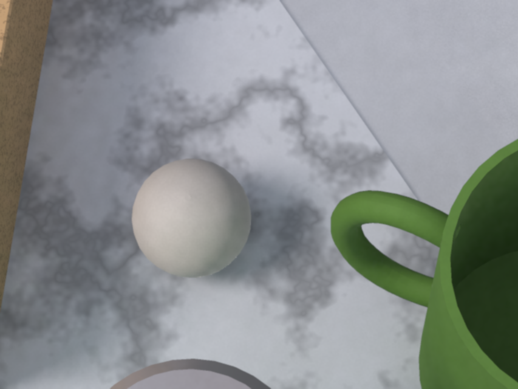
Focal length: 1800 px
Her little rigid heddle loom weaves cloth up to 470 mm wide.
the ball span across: 40 mm
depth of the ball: 589 mm
